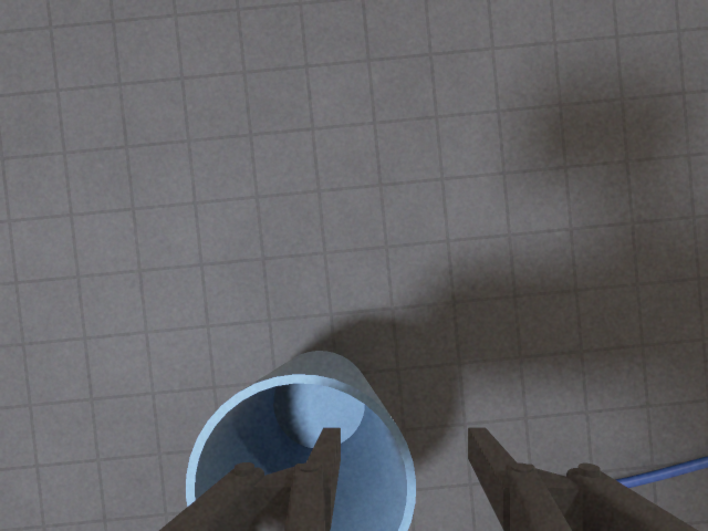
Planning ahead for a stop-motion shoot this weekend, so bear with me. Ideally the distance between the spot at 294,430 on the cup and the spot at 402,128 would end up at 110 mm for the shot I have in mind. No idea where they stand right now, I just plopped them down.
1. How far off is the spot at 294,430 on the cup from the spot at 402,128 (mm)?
169
